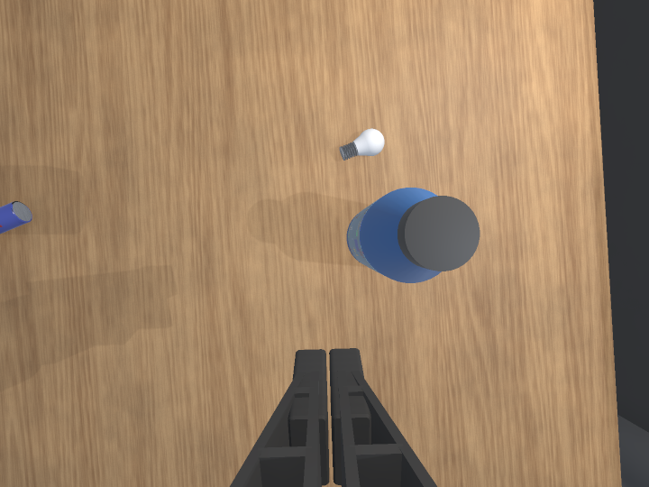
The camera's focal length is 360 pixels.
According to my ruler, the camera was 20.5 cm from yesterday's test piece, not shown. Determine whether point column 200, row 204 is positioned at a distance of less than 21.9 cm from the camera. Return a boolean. False
